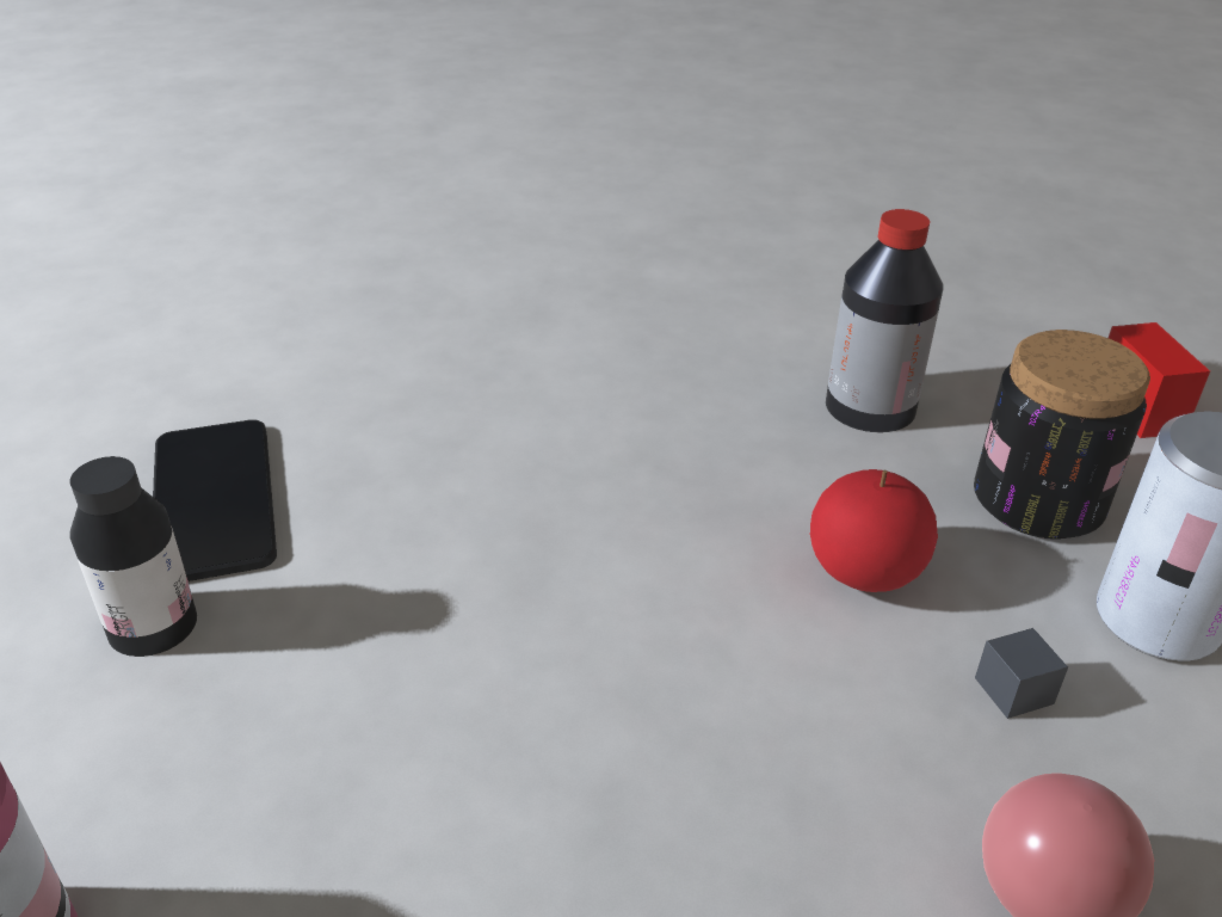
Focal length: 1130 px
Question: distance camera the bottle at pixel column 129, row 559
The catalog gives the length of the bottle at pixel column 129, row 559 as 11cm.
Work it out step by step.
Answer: Real size = 11.0 cm (your figure)
Endpoints: (96, 458), (161, 652)
Size in pixels = √((161 − 96)² + (652 − 458)²) = 205 px
Depth = focal length × real size / size in pixels = 1130 × 11.0 / 205 = 60.6 cm
